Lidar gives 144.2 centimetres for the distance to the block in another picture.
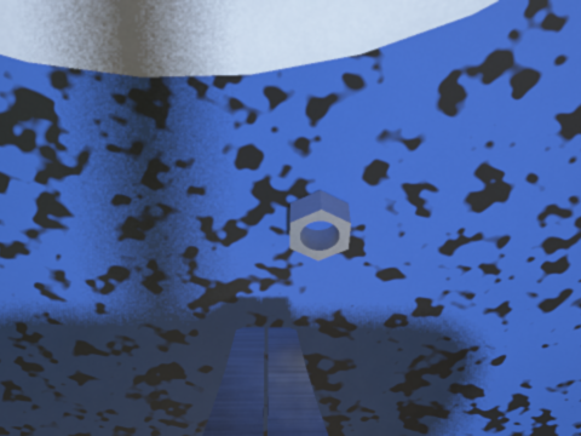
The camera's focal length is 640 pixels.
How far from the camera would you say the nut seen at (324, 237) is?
14.4 centimetres.

